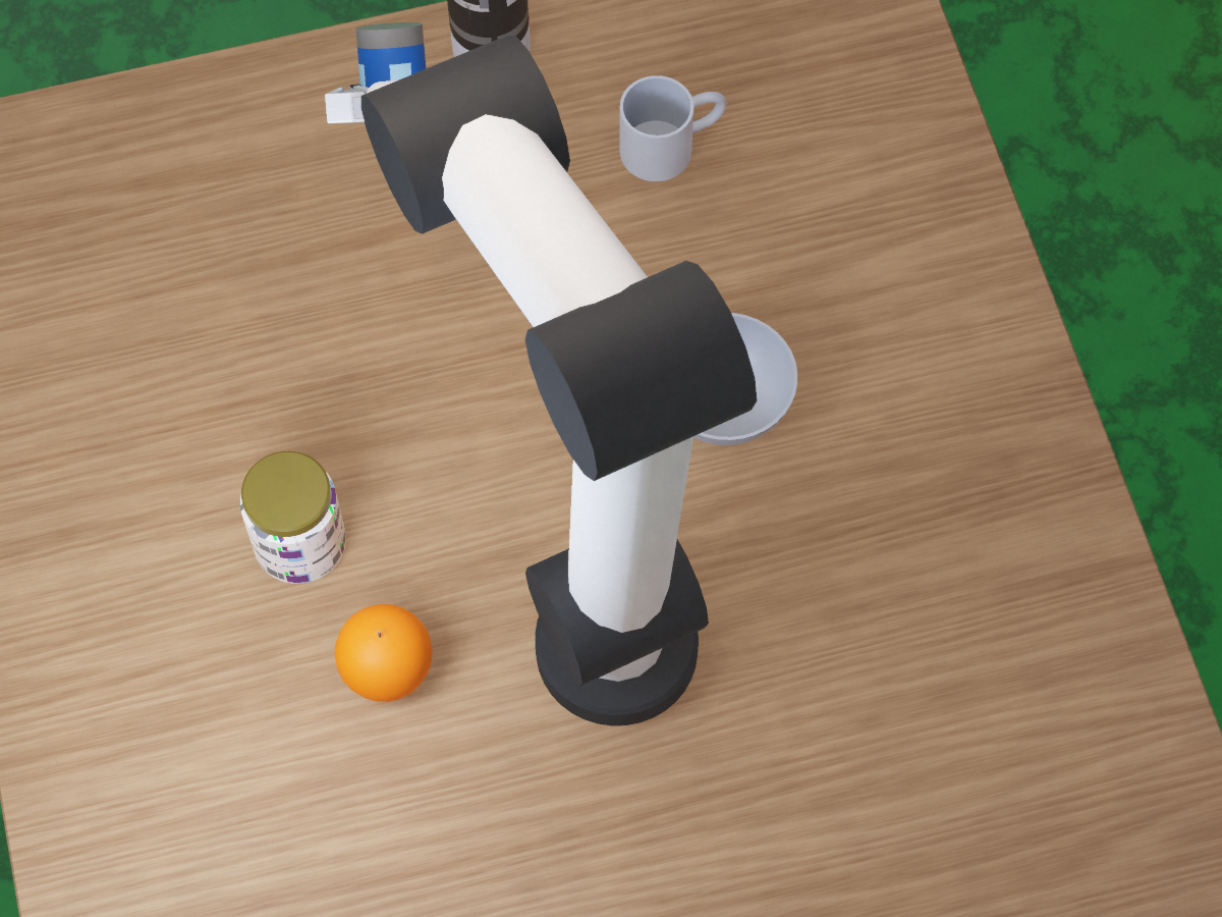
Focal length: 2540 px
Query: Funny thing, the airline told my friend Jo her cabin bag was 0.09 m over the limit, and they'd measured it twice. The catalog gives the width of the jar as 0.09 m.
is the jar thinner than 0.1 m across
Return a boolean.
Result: True
